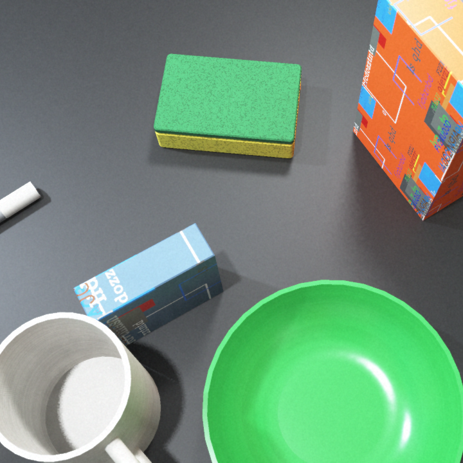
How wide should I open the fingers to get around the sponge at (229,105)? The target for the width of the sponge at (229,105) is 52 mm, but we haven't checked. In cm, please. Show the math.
Depth ≈ 56.4 cm
Endpoints: (223, 151), (231, 58)
Span in pixels = √((231 − 223)² + (151 − 58)²) = 93 px
Focal length ≈ 710 px
Actual span = depth × span in pixels ÷ focal length = 56.4 × 93 ÷ 710 = 7.4 cm
